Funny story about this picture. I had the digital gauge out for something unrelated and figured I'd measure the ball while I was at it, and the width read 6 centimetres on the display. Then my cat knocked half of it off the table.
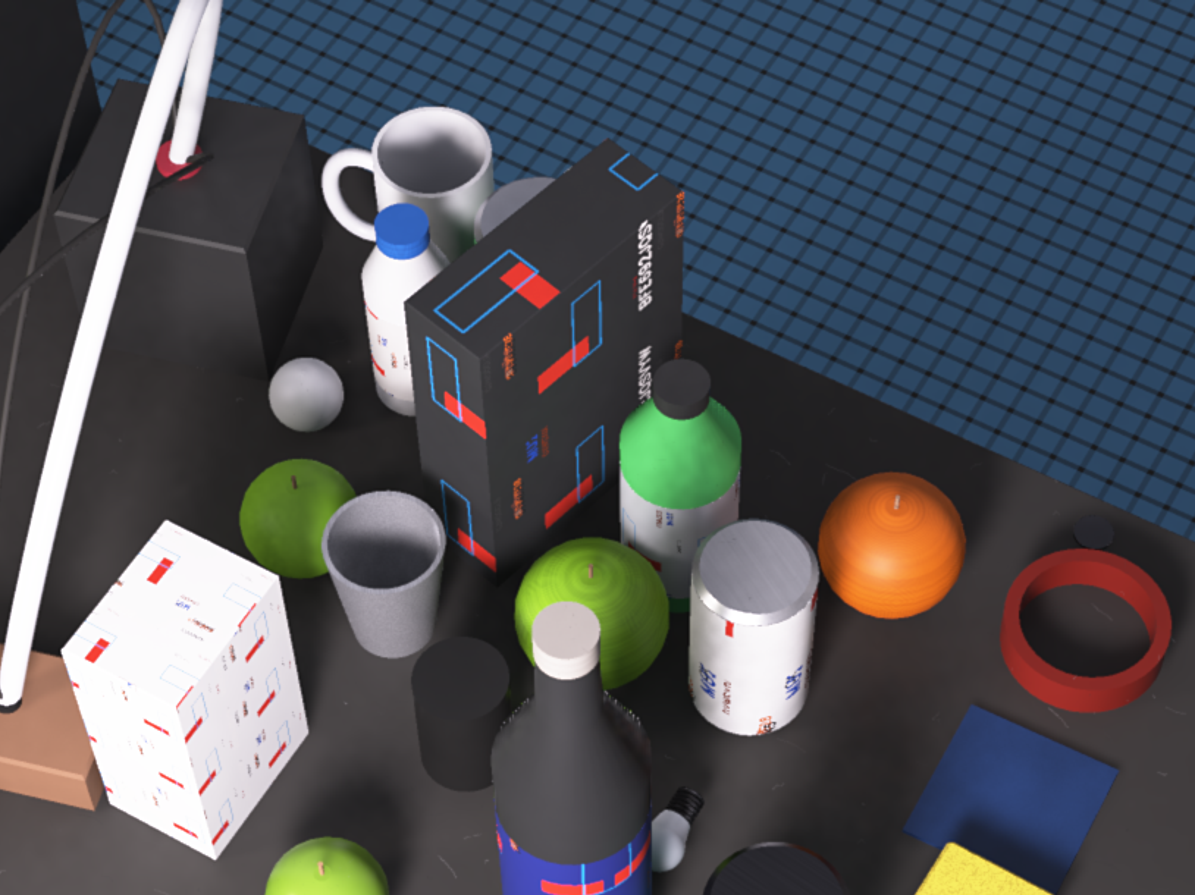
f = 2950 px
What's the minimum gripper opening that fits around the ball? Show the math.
Actual size ≈ 6.0 cm (as stated)
So the width is 6.0 cm.
